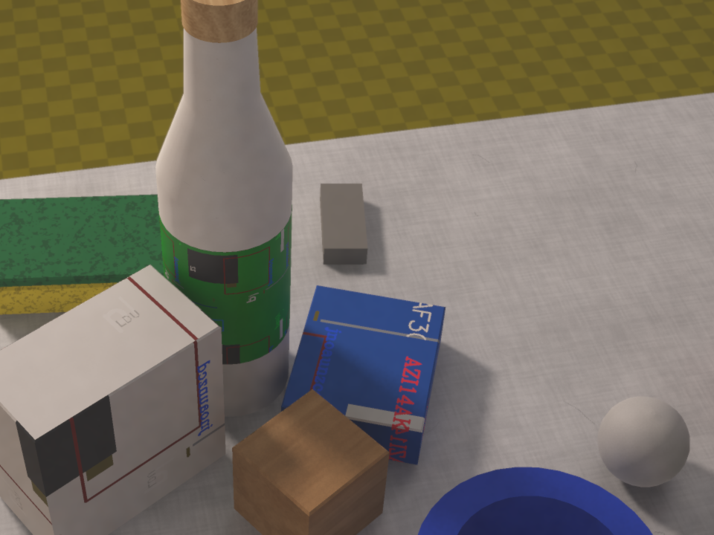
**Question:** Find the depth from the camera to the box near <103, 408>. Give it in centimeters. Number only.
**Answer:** 52.1

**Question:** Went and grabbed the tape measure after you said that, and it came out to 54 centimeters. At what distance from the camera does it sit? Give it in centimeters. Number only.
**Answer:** 54

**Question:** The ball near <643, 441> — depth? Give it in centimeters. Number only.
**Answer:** 60.8

